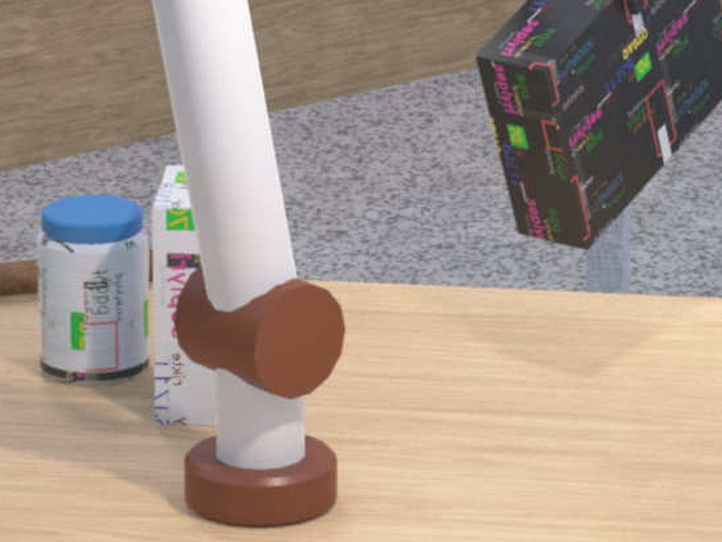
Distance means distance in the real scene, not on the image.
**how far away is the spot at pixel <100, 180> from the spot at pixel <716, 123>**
approximately 0.91 m

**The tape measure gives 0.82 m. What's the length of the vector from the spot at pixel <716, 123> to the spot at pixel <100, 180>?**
0.82 m

